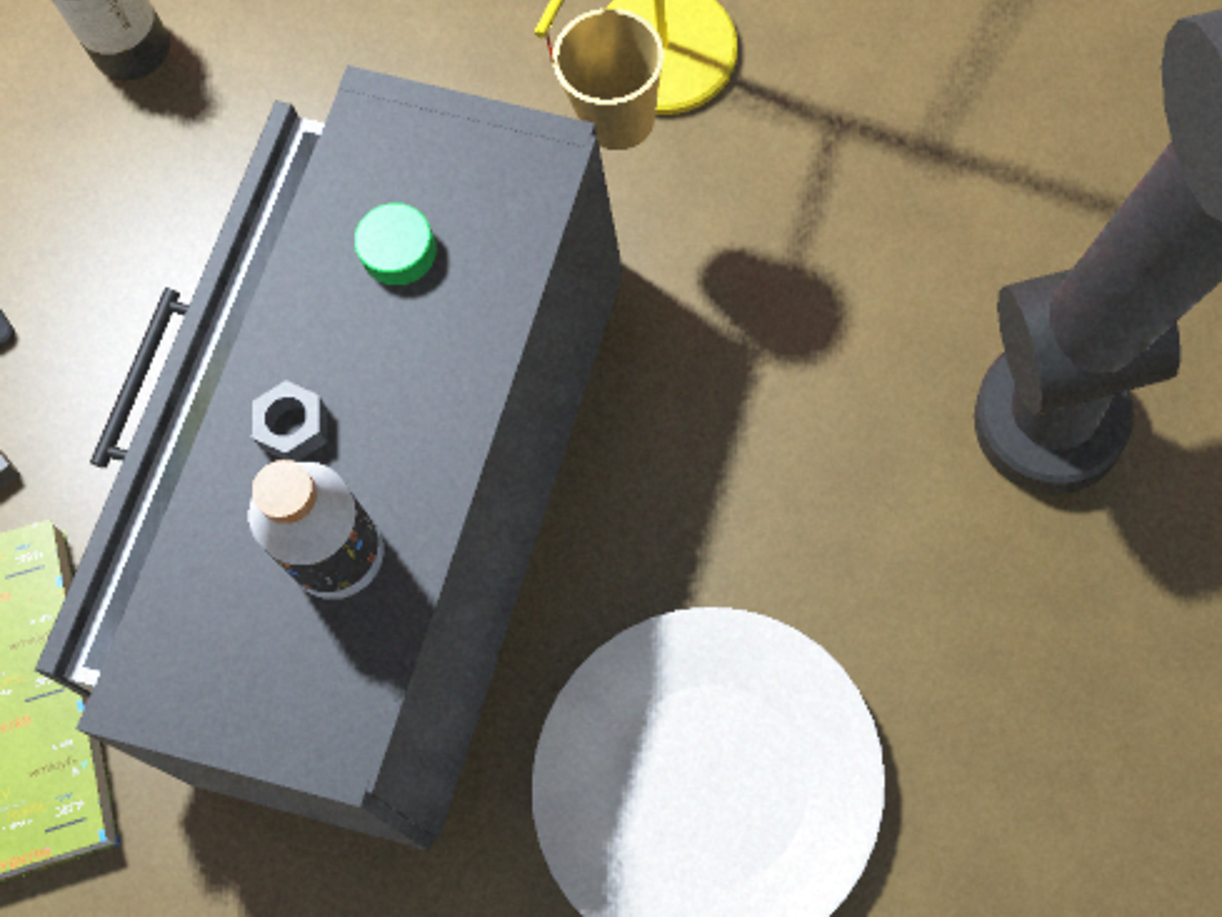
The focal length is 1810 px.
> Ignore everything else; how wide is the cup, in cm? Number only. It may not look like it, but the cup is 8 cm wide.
8
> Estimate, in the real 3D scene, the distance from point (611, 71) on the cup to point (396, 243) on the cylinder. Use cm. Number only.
24
